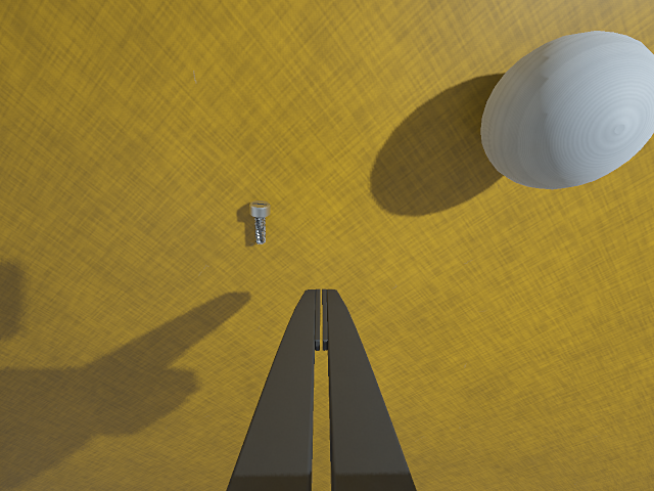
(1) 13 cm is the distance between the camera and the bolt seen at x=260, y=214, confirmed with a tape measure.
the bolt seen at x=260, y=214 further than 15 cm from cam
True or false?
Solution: False.
